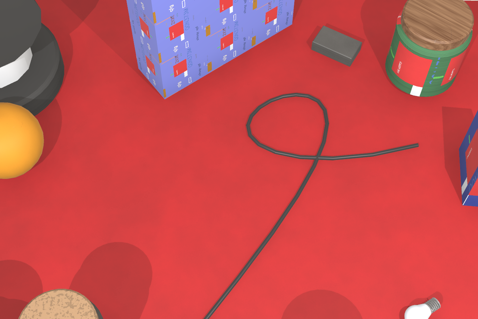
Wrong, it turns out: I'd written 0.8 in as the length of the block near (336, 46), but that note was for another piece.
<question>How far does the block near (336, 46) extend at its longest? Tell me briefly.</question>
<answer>I make the block near (336, 46) about 2.1 in.</answer>
